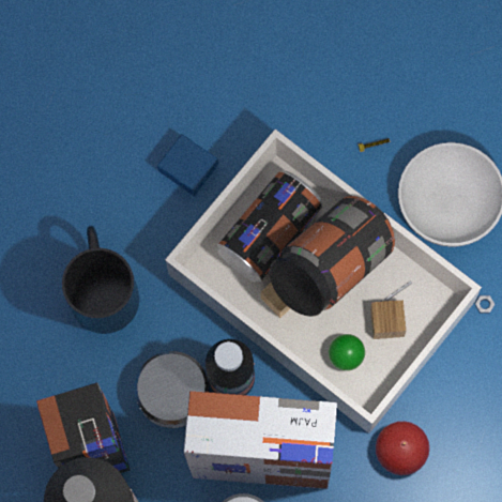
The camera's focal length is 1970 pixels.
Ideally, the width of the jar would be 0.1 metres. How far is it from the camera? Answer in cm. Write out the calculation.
Real size ≈ 8.3 cm
Edges: (307, 228), (356, 283)
Apparent size = √((356 - 307)² + (283 - 228)²) = 74 px
Distance = focal length · real size / apparent size = 1970 · 8.3 / 74 = 221.0 cm
